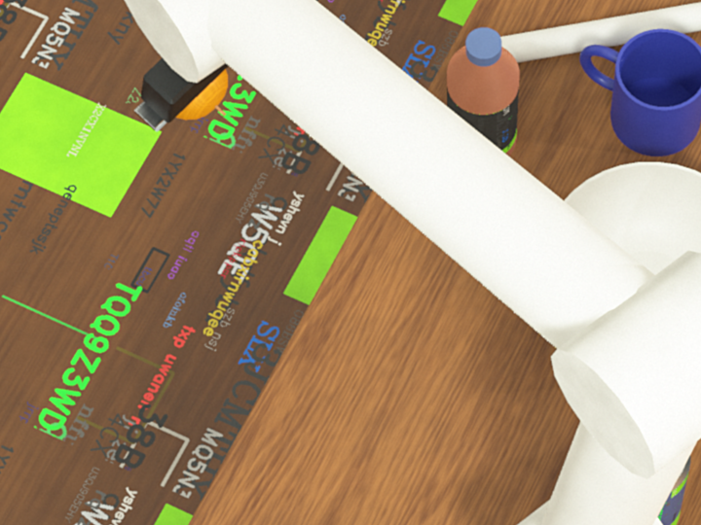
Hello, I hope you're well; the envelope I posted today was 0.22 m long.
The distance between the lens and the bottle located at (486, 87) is 2.36 m.
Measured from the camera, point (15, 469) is 3.02 m away.
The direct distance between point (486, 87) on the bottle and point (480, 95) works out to 0.01 m.
